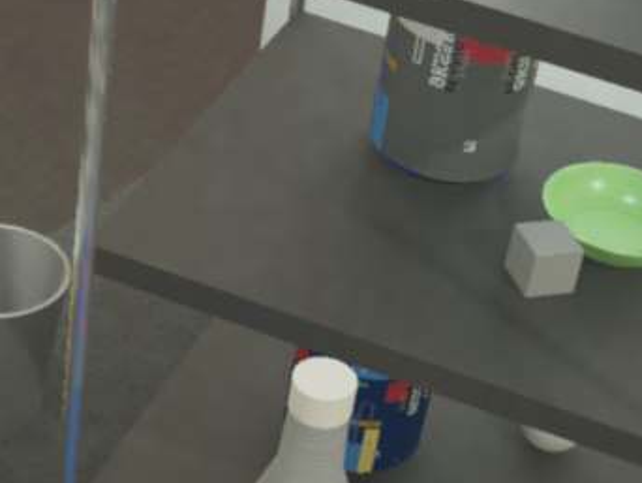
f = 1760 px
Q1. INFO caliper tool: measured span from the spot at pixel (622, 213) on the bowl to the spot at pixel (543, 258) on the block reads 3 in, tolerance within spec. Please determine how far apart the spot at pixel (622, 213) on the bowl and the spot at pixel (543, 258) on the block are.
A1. 3 in

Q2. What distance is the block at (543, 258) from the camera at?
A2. around 26.5 in

